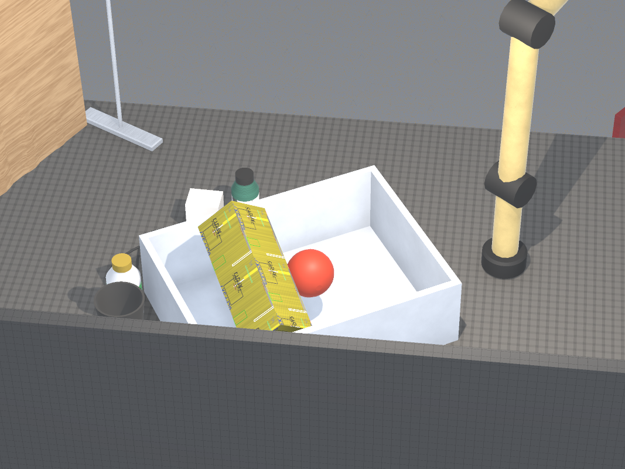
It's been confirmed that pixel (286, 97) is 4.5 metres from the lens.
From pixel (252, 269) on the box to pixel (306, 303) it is 0.2 metres.
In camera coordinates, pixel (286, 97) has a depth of 4.5 metres.
